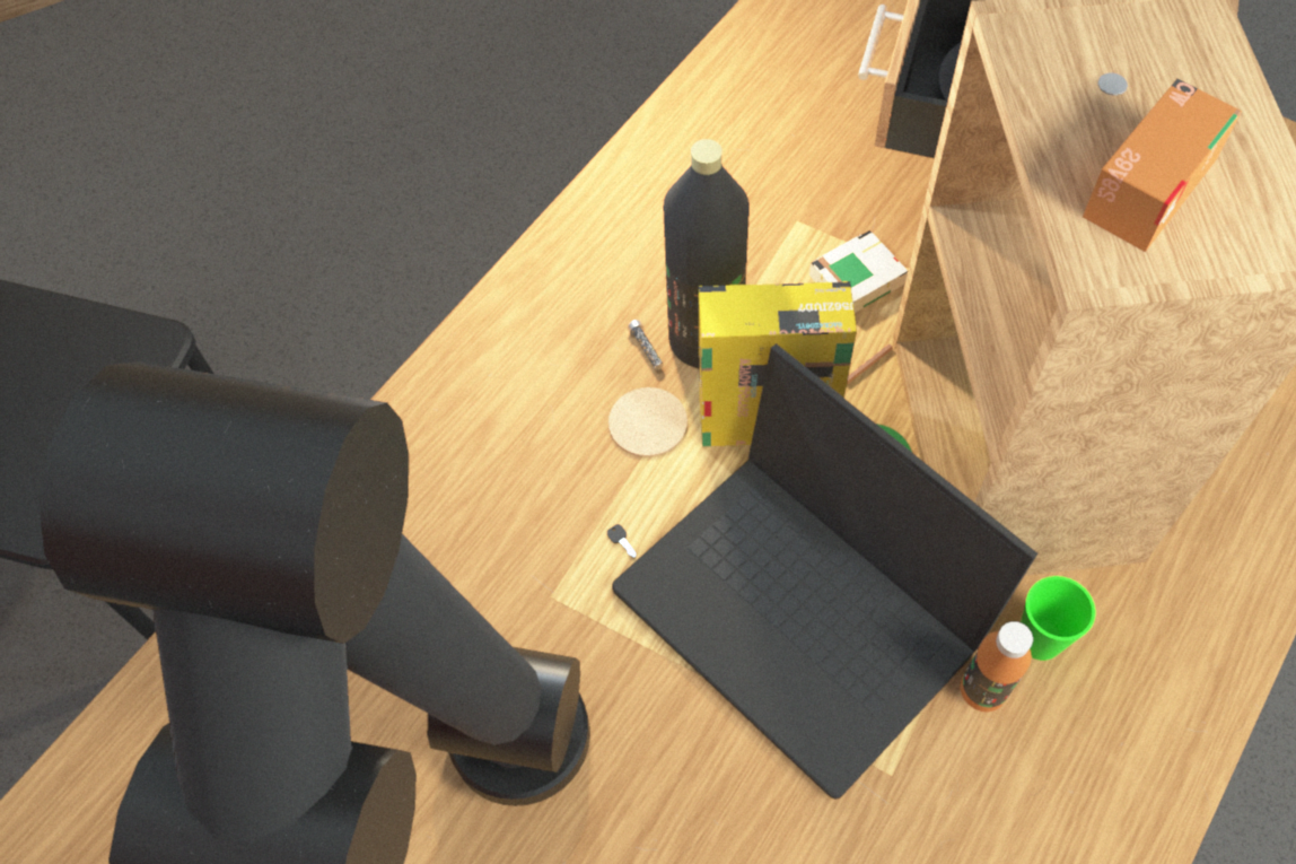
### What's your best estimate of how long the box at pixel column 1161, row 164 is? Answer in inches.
4.9 in

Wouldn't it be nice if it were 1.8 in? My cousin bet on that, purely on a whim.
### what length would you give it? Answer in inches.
4.9 in

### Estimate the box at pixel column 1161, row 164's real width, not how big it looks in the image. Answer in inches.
2.3 in

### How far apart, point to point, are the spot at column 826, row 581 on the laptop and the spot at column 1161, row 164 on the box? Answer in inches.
22.5 in

